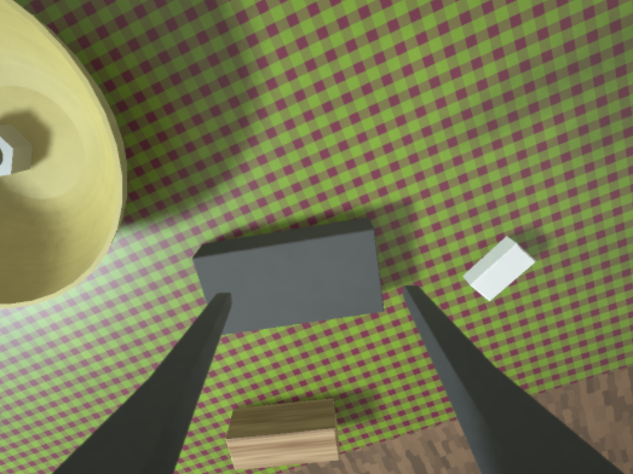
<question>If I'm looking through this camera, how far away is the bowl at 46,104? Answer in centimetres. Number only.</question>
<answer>22.5</answer>
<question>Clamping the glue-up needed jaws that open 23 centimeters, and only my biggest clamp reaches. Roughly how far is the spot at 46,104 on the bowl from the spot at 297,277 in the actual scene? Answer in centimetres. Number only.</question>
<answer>21</answer>
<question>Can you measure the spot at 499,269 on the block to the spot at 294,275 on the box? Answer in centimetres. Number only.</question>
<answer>15.6</answer>
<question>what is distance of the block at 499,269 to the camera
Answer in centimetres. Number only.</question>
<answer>26.5</answer>
